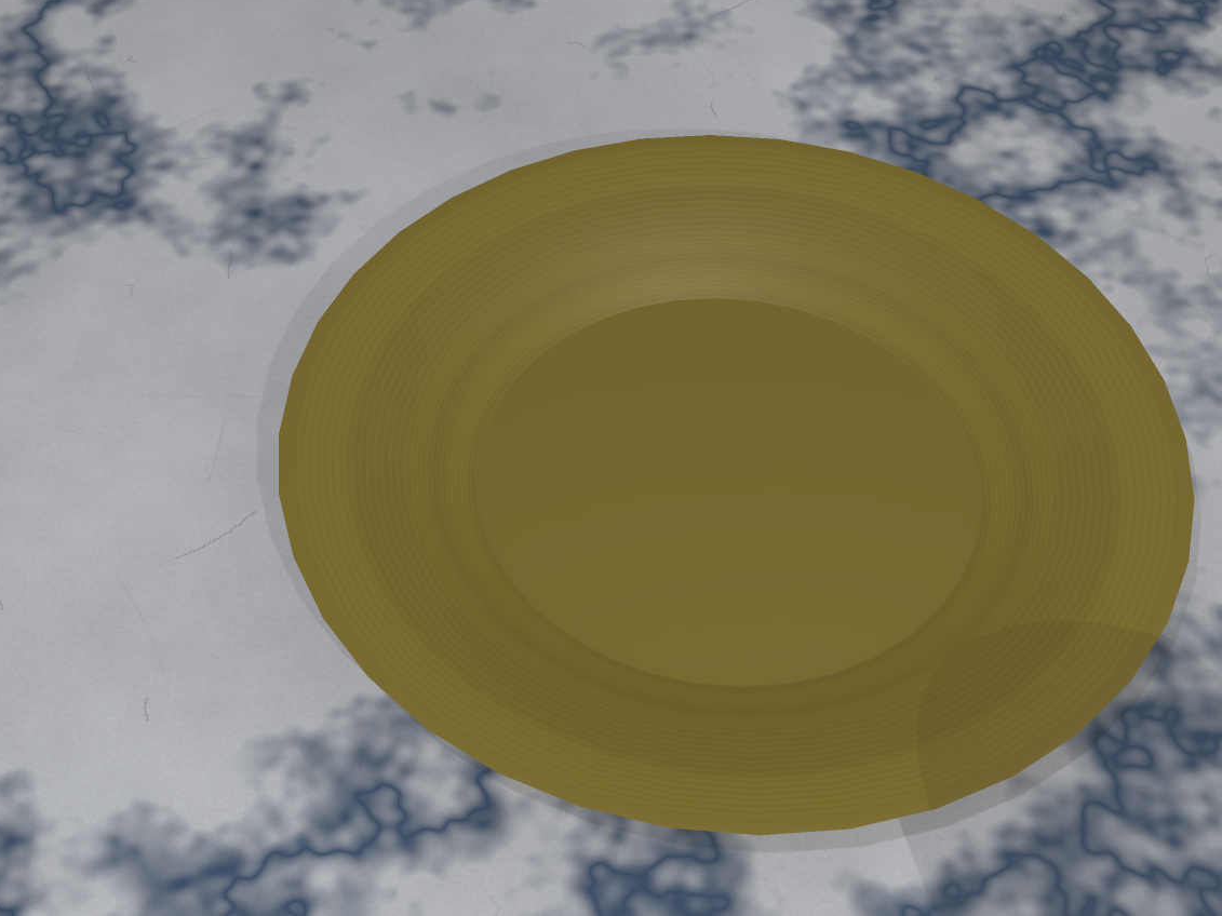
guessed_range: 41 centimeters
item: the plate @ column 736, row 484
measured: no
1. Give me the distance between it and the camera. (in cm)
roughly 41.6 cm
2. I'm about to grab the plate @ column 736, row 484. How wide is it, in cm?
roughly 17.4 cm
